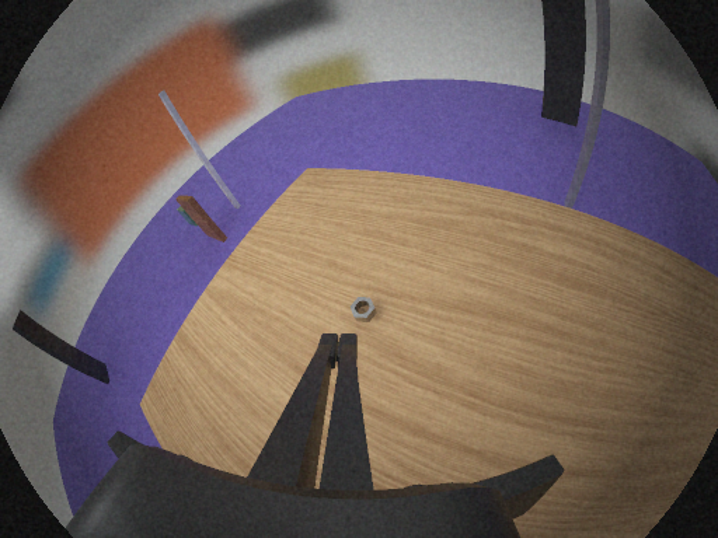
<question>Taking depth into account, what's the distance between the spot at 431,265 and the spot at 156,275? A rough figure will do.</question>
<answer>Looks like 2.71 m.</answer>
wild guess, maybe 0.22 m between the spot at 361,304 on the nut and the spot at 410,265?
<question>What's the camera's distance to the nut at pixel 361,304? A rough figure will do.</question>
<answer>Around 0.29 m.</answer>
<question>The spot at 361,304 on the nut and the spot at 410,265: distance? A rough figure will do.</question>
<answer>I'd say 0.08 m.</answer>
